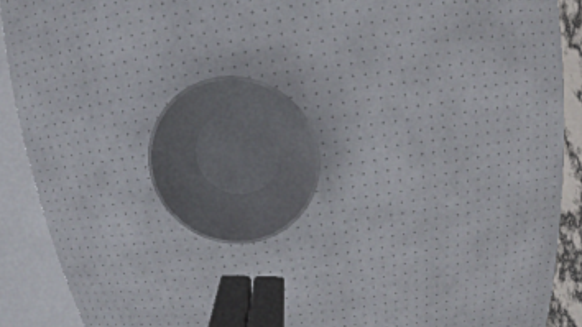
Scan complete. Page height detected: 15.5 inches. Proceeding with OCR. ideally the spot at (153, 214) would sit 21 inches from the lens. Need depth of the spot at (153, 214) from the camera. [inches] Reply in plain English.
Around 15.1 inches.
